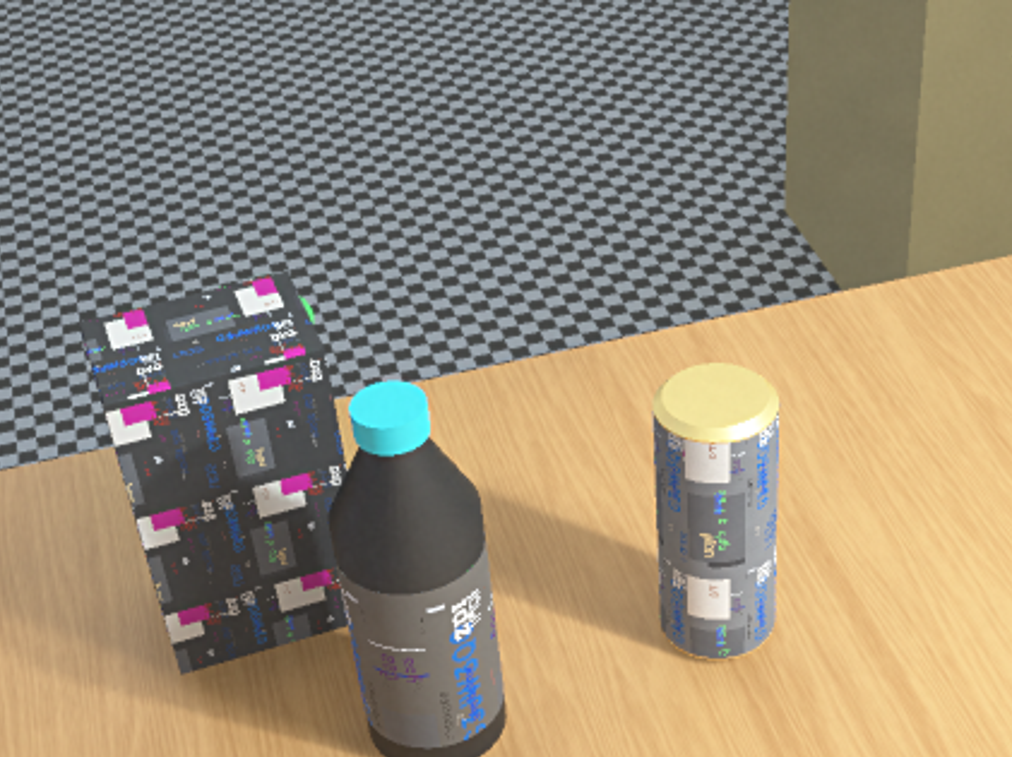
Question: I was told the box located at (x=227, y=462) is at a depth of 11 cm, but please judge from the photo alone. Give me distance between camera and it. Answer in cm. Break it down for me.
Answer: True span: about 16.9 cm
Endpoints: (189, 296), (289, 642)
Apparent span = sqrt((289 - 189)^2 + (642 - 296)^2) = 360 px
Focal length: about 1840 px
Depth = focal length * true span / apparent span = 1840 * 16.9 / 360 = 86.4 cm
